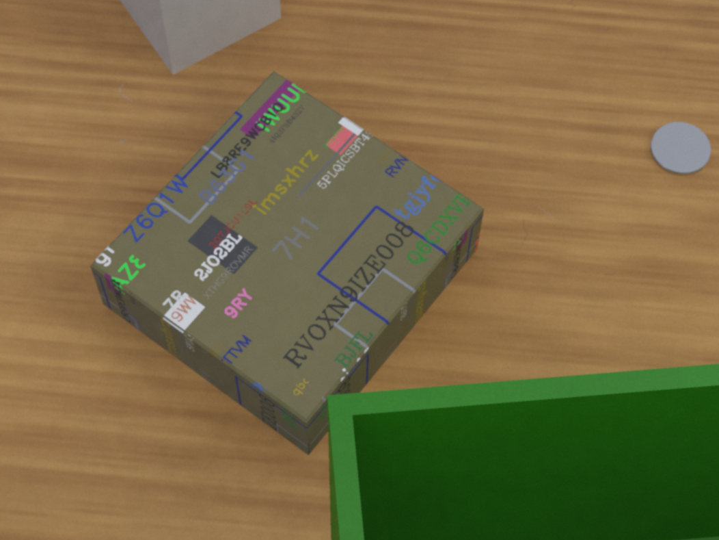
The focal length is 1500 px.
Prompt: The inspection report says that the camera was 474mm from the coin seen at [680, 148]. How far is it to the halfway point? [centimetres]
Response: 23.7cm.

